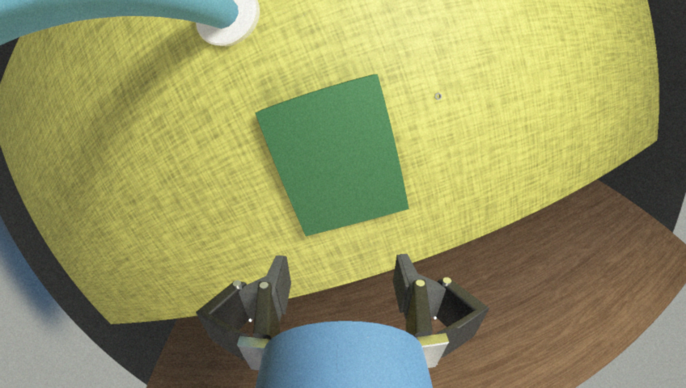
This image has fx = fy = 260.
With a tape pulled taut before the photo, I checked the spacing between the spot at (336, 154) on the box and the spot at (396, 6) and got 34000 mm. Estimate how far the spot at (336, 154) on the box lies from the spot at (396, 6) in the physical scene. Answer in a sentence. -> I think there's been a mix-up: it looks like 221 mm, not 34000 mm.
